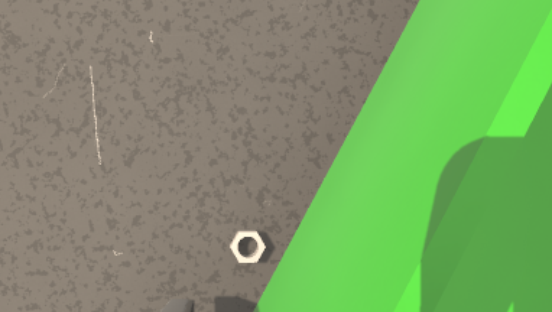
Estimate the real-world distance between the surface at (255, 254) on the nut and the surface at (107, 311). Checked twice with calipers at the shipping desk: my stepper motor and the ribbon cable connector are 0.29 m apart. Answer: It comes to 0.05 m.
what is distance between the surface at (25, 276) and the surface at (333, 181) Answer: Estimated: 0.101 m.
